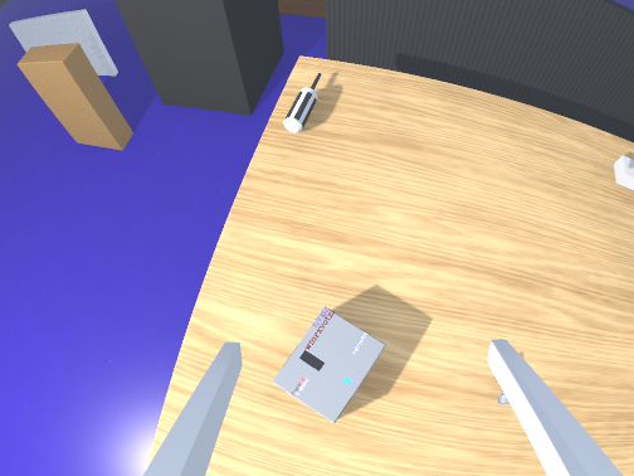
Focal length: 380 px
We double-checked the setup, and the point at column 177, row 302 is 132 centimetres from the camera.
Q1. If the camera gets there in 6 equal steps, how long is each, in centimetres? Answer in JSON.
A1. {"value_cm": 22}

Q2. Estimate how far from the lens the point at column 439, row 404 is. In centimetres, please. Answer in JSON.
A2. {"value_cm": 29.8}

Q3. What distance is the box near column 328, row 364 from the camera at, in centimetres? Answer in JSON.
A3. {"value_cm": 29.1}

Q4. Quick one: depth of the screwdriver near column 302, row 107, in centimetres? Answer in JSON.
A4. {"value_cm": 40.5}

